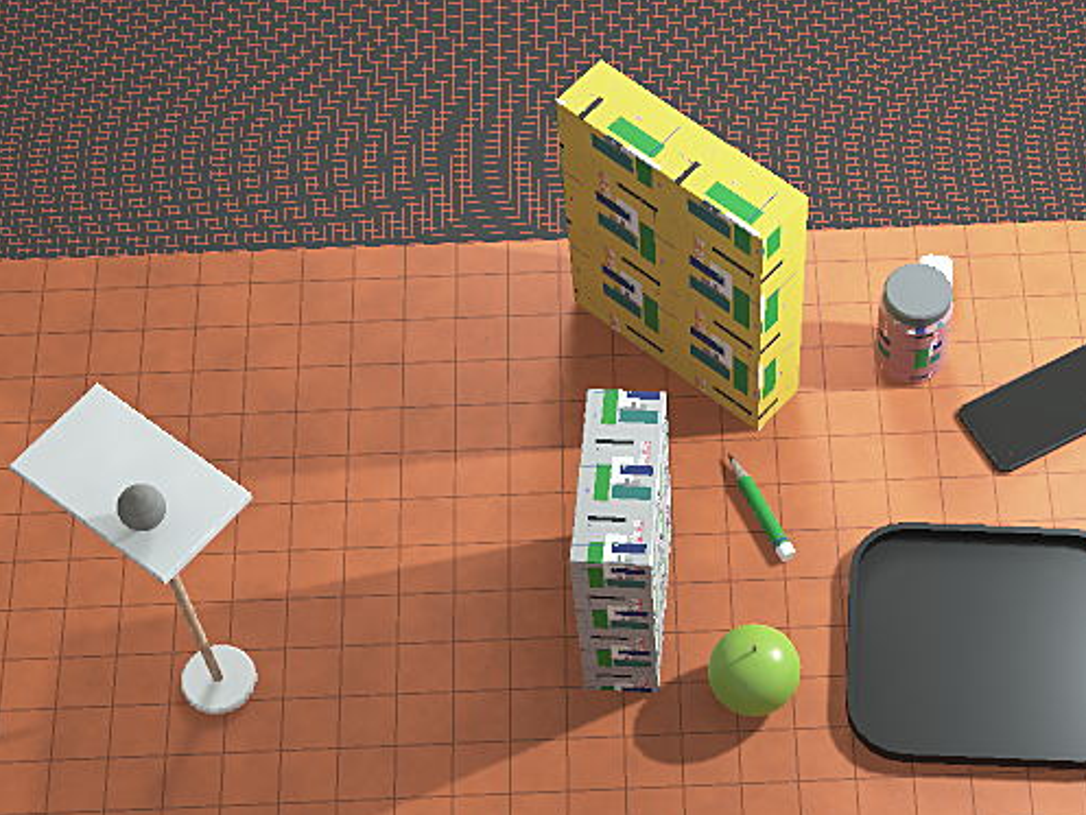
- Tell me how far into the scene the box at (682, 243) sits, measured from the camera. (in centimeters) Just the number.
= 181
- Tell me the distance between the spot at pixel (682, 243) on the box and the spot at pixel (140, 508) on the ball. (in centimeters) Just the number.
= 51
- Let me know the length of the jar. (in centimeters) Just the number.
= 10
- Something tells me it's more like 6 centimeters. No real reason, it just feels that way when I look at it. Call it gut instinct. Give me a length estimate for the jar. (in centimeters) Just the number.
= 10
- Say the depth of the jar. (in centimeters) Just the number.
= 190
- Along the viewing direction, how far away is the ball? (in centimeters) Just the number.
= 153
